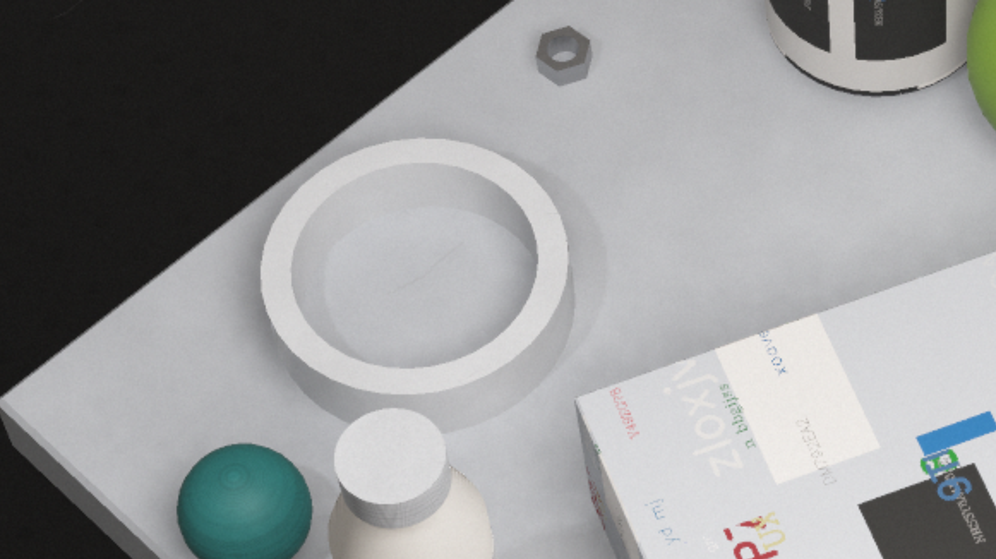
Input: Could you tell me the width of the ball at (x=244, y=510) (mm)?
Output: 38mm.
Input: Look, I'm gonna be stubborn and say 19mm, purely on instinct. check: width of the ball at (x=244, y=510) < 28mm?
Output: No.
